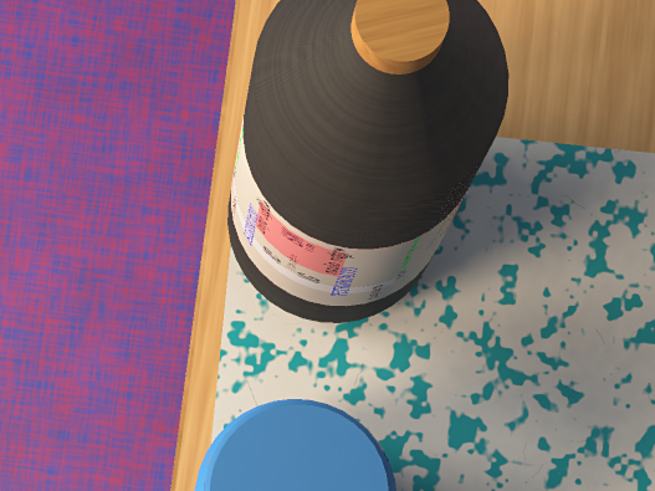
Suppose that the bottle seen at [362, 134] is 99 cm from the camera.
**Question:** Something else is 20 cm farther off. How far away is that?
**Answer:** 119 cm

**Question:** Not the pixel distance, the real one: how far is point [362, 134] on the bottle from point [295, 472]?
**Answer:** ~18.4 cm

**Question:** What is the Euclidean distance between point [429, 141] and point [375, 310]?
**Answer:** ~24.5 cm

